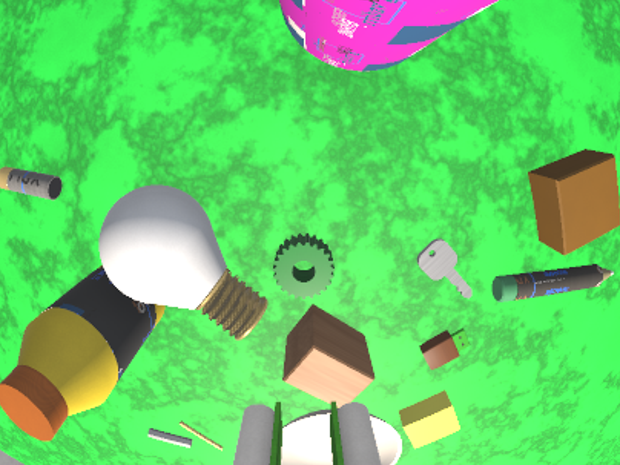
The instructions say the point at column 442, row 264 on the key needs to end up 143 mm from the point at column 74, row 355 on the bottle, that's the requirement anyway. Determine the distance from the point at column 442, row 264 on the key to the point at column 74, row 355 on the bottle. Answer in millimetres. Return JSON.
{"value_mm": 184}

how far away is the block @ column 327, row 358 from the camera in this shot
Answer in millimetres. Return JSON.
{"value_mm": 150}

